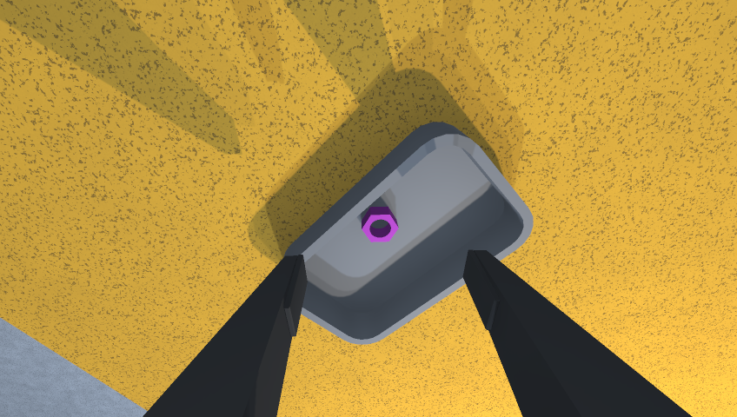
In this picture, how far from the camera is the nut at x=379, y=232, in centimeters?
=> 18.1 centimeters
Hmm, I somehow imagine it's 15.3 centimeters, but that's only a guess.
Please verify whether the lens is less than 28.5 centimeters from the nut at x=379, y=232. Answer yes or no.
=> yes
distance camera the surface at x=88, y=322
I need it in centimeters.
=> 21.7 centimeters
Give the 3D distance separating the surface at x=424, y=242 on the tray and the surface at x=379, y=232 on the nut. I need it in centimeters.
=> 3.3 centimeters
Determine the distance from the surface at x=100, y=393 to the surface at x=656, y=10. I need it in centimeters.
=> 273.7 centimeters
